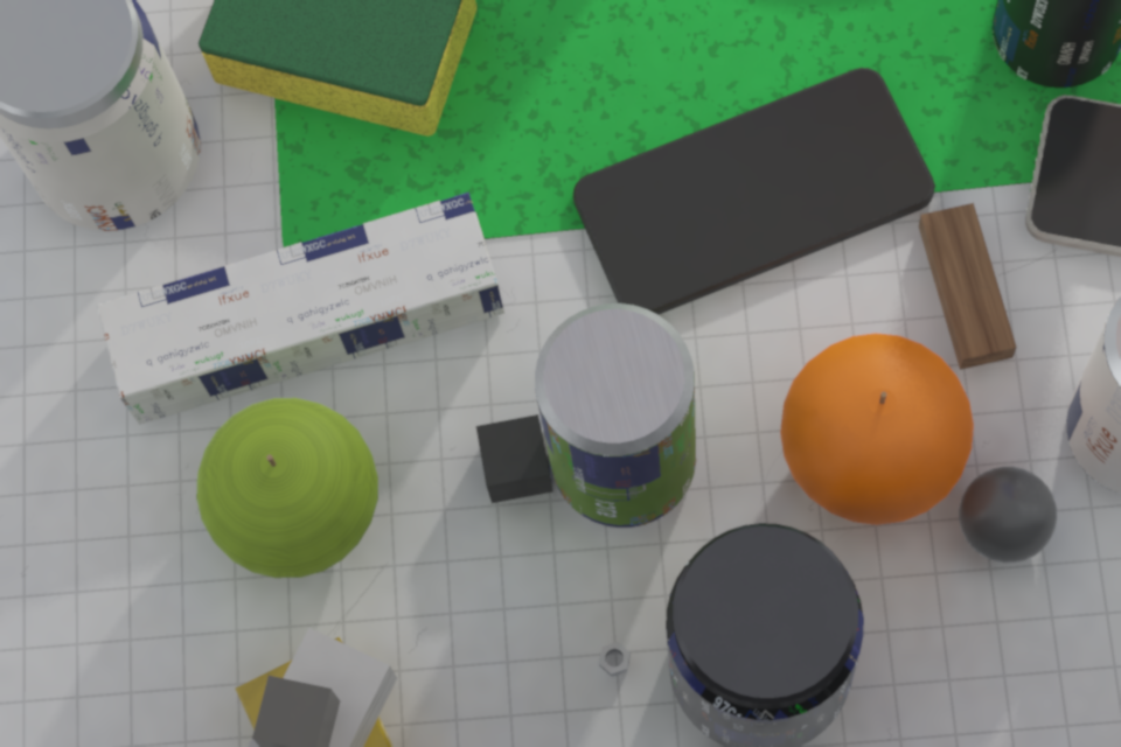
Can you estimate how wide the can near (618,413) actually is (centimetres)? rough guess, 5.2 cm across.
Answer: Roughly 6.3 cm
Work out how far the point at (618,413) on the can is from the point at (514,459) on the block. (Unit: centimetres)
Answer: Roughly 10.6 cm
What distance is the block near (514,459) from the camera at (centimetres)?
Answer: Roughly 109.2 cm
